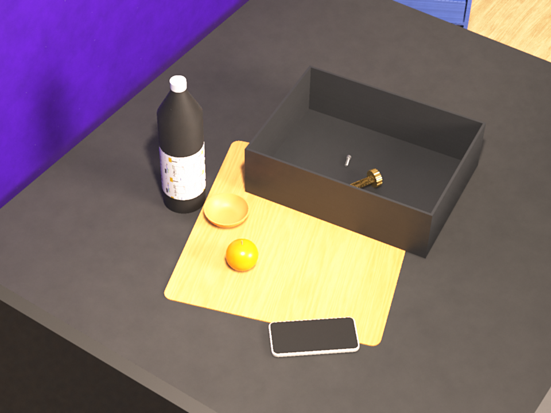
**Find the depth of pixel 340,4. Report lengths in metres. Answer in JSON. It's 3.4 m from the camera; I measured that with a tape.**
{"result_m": 3.4}

